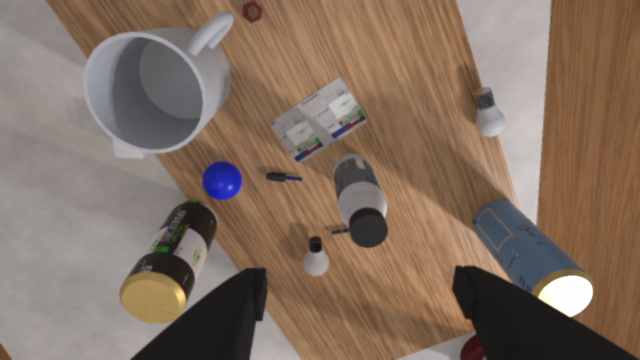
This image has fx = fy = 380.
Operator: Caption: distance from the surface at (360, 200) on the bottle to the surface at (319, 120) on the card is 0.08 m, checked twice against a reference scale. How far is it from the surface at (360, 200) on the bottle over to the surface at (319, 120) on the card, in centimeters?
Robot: 8 cm
